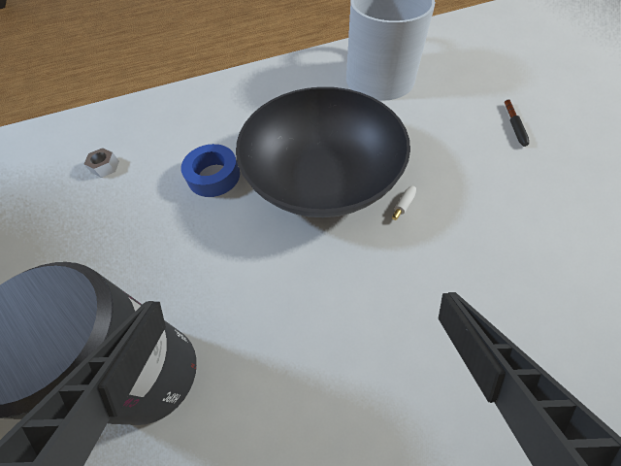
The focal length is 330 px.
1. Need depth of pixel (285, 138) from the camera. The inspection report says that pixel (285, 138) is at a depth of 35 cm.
The depth is 35 cm.
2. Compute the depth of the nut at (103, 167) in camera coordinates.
That's 33.9 cm.
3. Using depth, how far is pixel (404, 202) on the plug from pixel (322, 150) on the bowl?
I get 10.4 cm.
